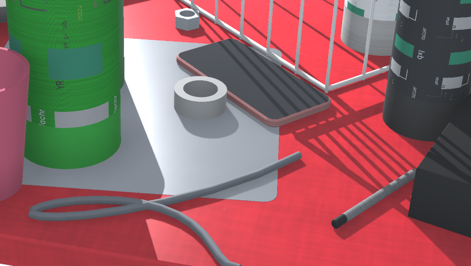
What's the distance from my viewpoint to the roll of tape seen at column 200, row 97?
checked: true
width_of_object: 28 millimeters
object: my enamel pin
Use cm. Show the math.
Actual span ≈ 4.7 cm
Endpoints: (174, 97), (226, 97)
Span in pixels = 226 - 174 = 52 px
Focal length ≈ 960 px
Depth = focal length * actual span / span in pixels = 960 * 4.7 / 52 = 86.8 cm
